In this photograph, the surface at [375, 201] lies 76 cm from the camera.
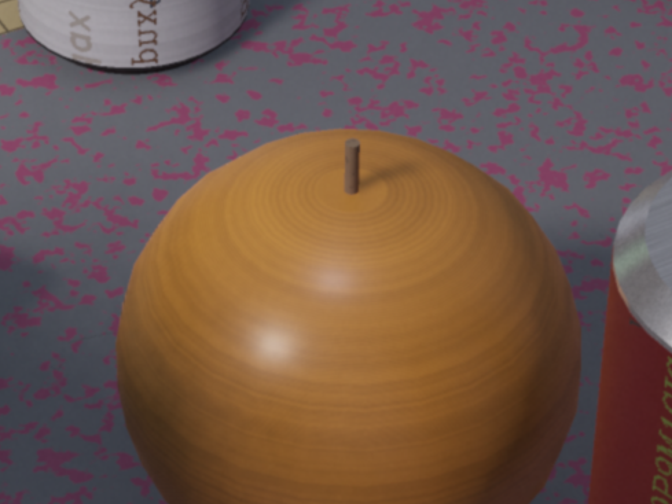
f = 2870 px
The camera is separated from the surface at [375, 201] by 76 cm.
